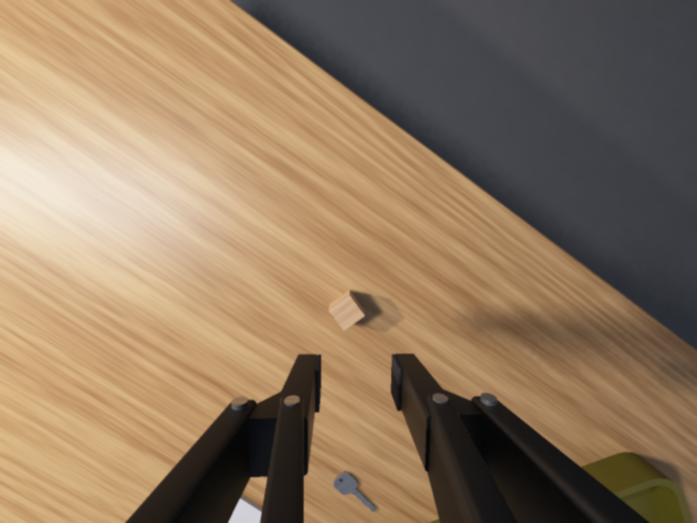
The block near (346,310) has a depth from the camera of 9.7 inches.
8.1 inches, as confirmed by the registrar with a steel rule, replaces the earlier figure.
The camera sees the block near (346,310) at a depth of 8.1 inches.
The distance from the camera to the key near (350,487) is 9.4 inches.
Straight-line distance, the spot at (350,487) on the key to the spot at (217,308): 7.4 inches.
